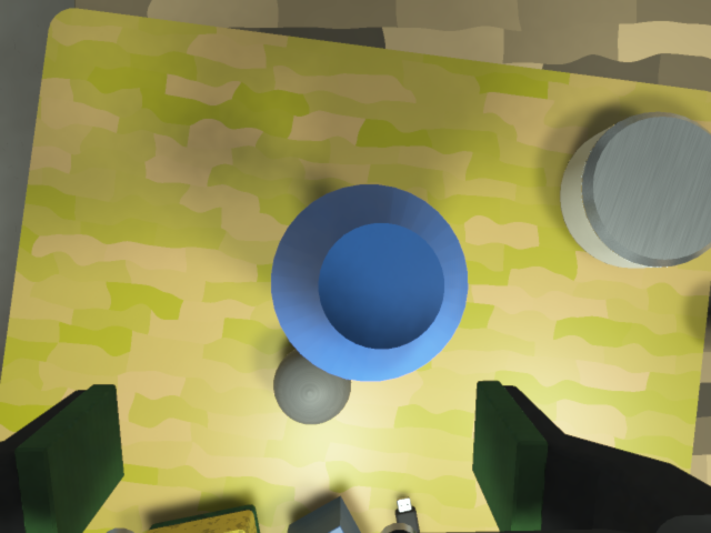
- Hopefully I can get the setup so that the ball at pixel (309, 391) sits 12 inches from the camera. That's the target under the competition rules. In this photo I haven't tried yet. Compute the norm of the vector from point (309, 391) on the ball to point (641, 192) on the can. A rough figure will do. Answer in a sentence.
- They're about 8 inches apart.
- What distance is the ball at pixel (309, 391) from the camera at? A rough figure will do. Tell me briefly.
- About 10 inches.
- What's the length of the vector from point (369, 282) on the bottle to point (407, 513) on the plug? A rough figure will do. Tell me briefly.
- Somewhere around 9 inches.
